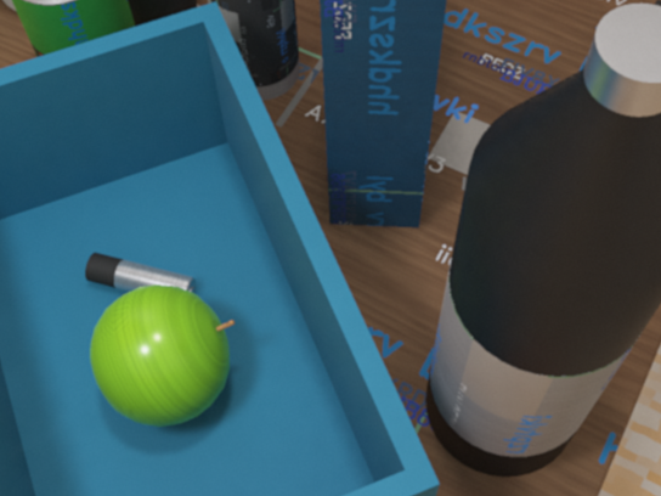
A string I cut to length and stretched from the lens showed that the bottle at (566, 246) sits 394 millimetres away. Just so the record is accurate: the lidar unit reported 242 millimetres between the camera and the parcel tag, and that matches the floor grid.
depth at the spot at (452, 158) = 784 millimetres
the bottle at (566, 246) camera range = 394 millimetres
